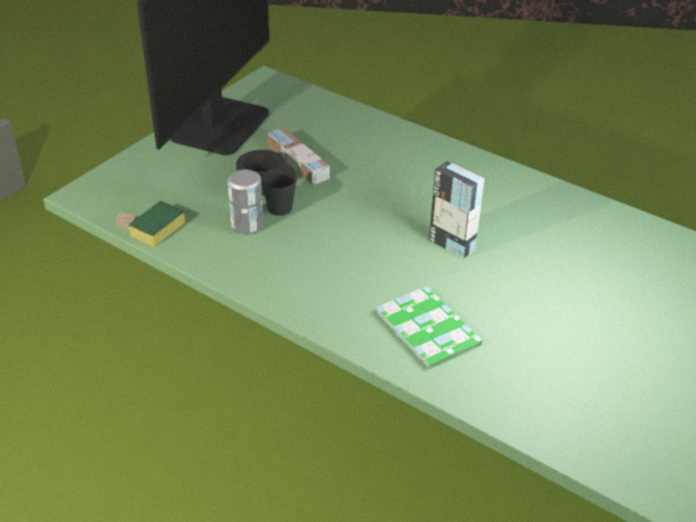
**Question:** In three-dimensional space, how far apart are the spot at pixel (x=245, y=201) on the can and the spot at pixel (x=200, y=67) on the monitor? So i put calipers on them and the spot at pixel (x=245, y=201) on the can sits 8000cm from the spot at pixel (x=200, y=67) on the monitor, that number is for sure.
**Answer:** About 38cm, going by the photo. Is 8000cm a typo?

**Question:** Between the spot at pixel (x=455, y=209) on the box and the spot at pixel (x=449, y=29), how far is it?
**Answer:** 254cm.

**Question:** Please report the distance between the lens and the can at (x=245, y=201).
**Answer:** 193cm.

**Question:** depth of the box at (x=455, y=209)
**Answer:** 188cm.

